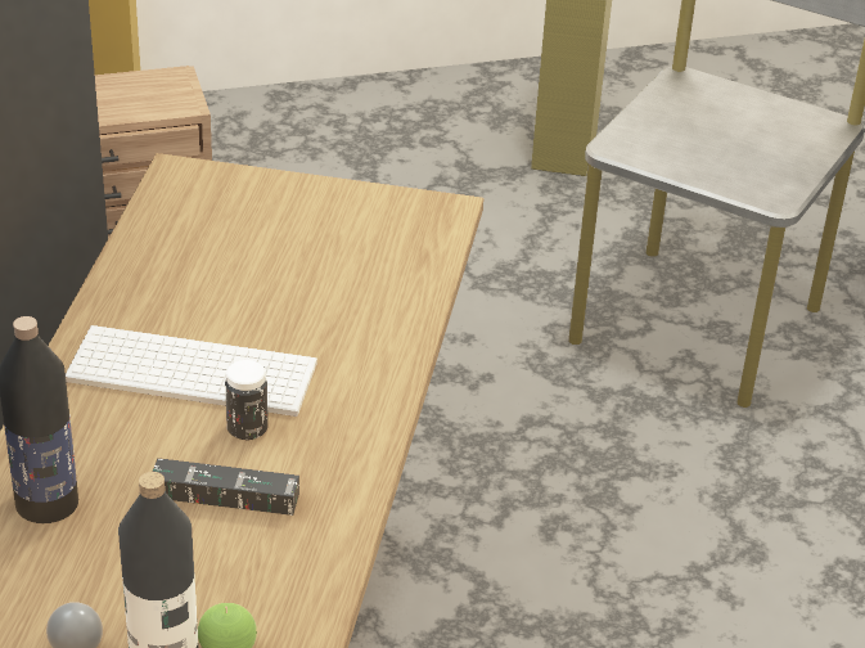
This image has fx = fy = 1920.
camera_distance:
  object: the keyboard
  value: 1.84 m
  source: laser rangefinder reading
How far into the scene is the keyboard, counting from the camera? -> 1.84 m
